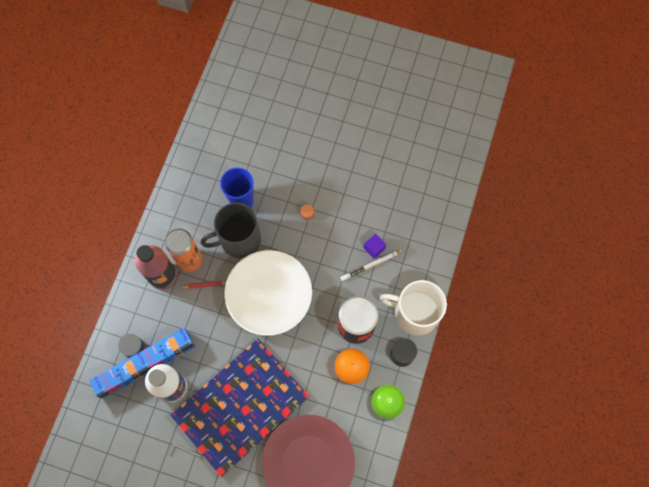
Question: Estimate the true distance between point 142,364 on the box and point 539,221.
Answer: 129 cm

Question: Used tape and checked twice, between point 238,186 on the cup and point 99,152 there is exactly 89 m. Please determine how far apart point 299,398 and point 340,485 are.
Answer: 18 cm

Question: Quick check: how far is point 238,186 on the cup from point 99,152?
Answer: 89 m can't be right. It looks like about 89 cm.

